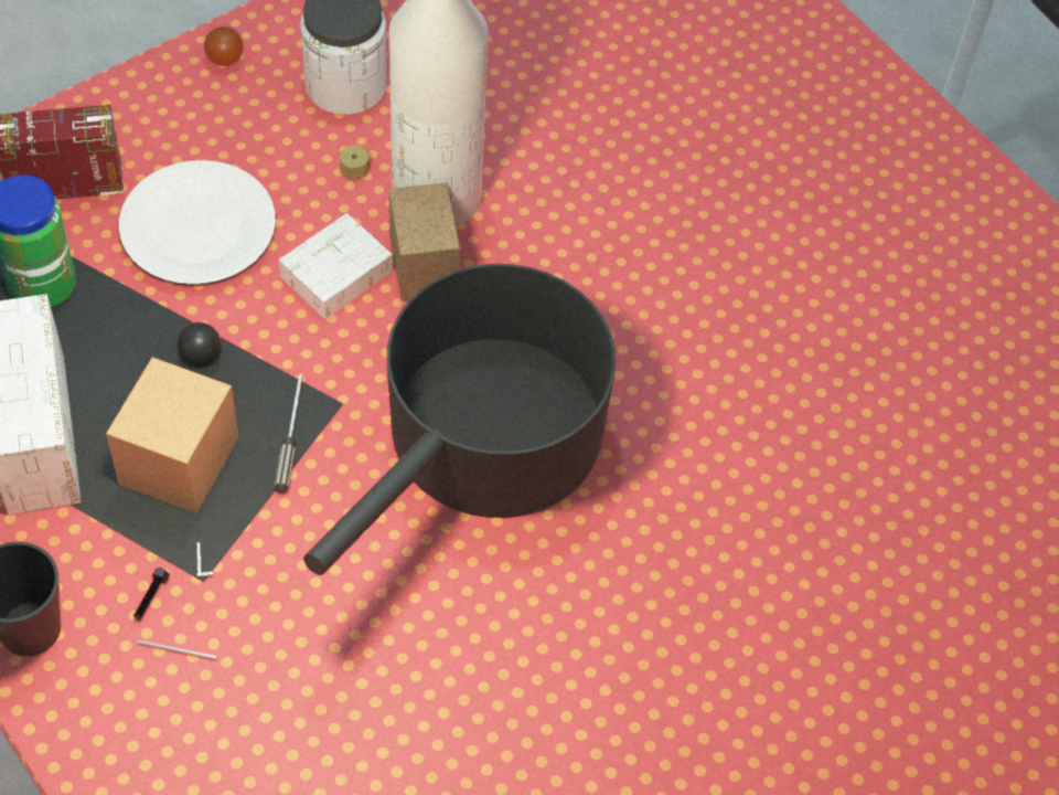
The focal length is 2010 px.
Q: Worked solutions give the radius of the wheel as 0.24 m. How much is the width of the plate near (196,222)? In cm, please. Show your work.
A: Depth ≈ 193.6 cm
Opposite edges: (119, 227), (274, 216)
Apparent size = √((274 − 119)² + (227 − 216)²) = 155 px
True size = depth × apparent size ÷ focal length = 193.6 × 155 ÷ 2010 = 14.9 cm
